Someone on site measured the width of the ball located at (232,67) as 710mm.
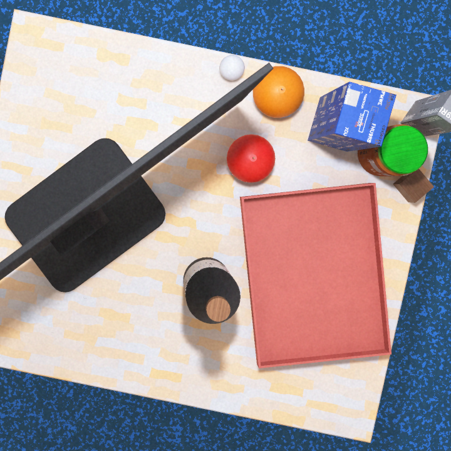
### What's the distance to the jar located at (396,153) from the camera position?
1201mm

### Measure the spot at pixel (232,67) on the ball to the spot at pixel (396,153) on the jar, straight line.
282mm

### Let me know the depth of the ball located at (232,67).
1291mm

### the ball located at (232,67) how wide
It looks closer to 39mm, so I'd double-check that 710mm.

